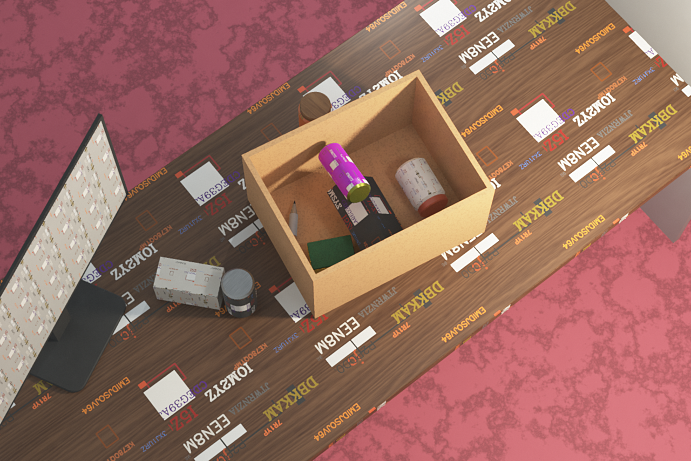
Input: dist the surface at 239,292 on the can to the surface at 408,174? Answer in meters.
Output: 0.44 meters.
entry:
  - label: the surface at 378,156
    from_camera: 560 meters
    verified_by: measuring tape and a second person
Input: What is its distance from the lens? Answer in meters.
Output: It looks closer to 3.09 meters, so I'd double-check that 560 meters.
